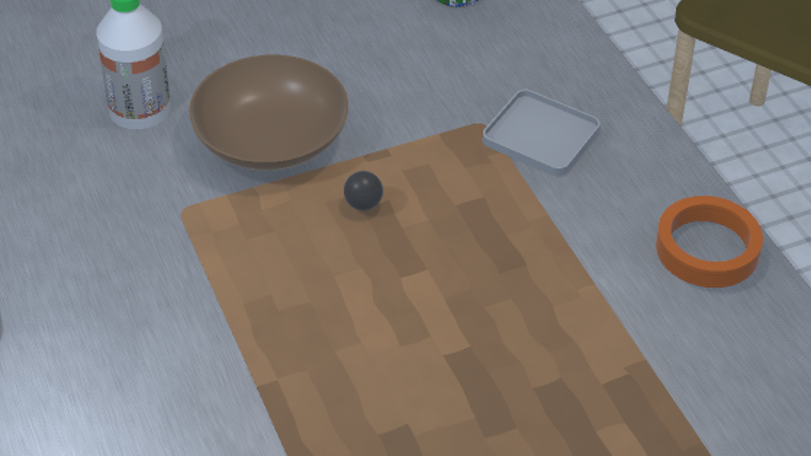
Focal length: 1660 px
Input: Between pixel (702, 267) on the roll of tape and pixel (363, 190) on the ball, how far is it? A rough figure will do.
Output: 1 ft
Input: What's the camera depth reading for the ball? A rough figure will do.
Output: 5 ft
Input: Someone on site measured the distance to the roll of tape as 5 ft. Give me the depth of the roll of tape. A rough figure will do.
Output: 5 ft
